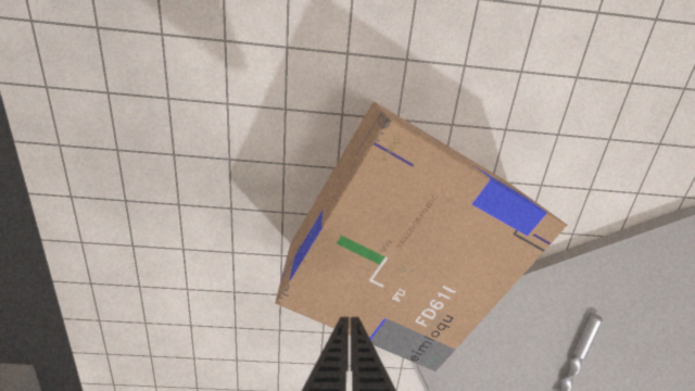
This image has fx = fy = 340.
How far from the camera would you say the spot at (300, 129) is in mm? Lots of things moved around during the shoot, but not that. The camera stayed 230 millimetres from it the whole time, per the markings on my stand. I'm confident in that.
230 millimetres
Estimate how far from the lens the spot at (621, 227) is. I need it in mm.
266 millimetres
